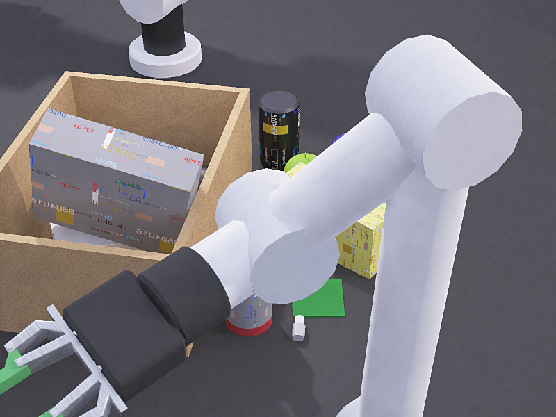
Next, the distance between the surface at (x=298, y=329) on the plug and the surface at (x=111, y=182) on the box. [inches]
The straight-line distance between the surface at (x=298, y=329) on the plug and the surface at (x=111, y=182) on the box is 12.4 inches.
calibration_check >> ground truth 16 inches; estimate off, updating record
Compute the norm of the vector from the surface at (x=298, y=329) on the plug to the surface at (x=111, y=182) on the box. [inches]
Straight-line distance, the surface at (x=298, y=329) on the plug to the surface at (x=111, y=182) on the box: 16 inches.
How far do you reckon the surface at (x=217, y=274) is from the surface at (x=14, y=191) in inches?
A string stretched from the surface at (x=217, y=274) to the surface at (x=14, y=191) would measure 33.2 inches.
